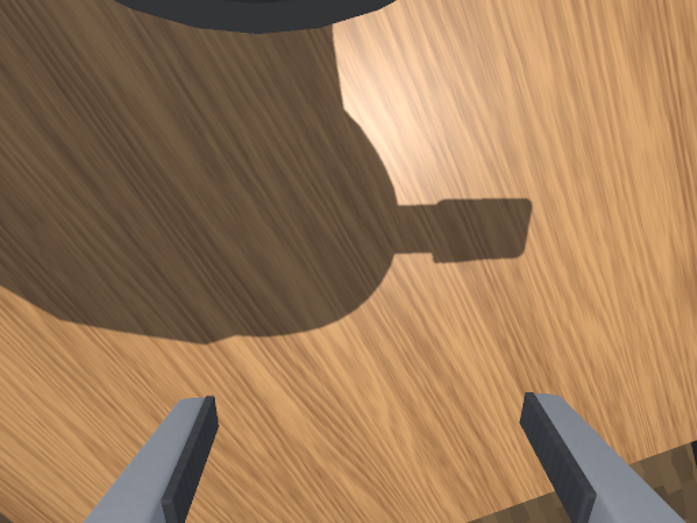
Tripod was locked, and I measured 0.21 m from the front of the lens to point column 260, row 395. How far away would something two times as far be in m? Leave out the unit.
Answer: 0.42
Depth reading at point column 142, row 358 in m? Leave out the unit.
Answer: 0.198
